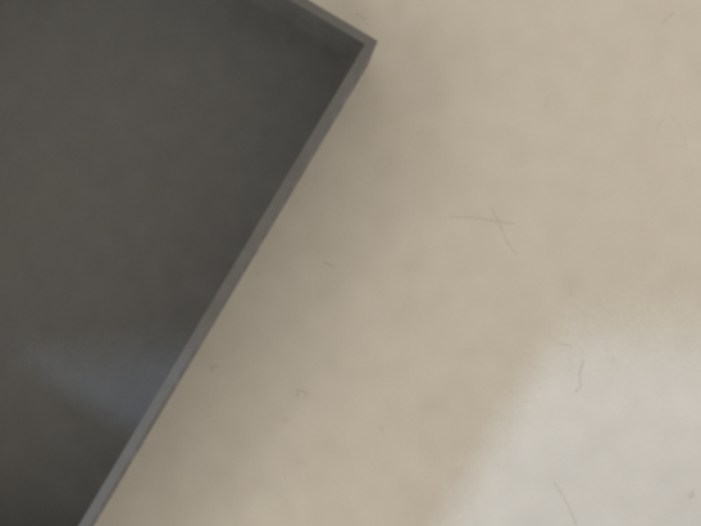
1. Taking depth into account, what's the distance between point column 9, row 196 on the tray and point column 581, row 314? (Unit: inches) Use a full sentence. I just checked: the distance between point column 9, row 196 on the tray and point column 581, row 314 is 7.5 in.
Going straight from point column 9, row 196 on the tray to point column 581, row 314 covers 7.5 in.
